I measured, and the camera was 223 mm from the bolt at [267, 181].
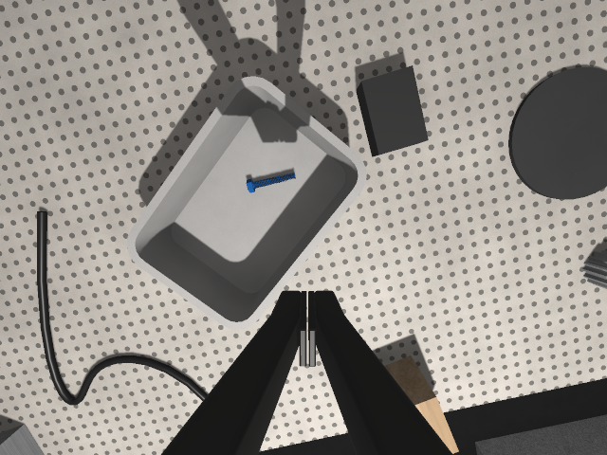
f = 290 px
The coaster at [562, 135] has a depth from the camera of 224 mm.
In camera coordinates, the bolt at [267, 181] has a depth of 223 mm.
